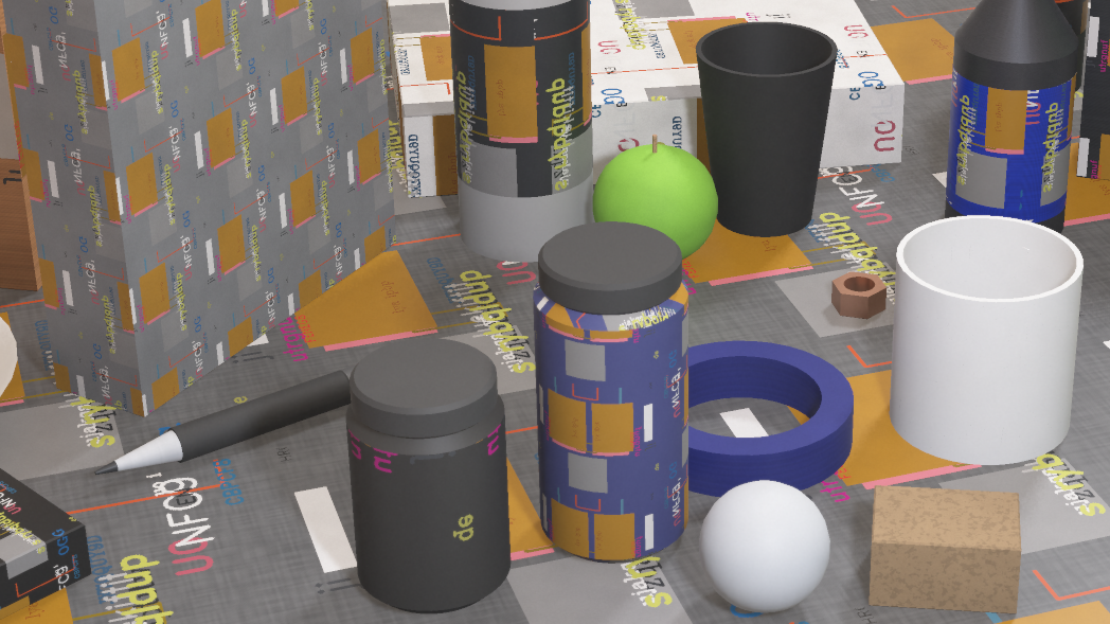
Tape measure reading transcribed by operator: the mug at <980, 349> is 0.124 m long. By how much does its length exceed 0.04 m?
0.084 m
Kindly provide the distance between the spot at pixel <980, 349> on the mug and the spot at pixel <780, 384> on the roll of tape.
~0.118 m
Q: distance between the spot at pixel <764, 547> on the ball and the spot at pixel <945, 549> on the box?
~0.08 m
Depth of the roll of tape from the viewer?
~1.193 m
